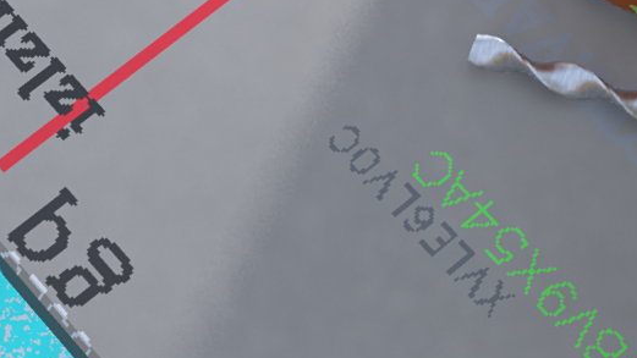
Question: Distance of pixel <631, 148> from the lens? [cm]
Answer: About 59.2 cm.

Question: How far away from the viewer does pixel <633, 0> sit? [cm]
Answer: About 59.5 cm.

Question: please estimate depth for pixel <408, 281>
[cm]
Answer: About 58 cm.

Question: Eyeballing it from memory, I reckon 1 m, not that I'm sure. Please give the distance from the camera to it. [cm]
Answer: About 58 cm.

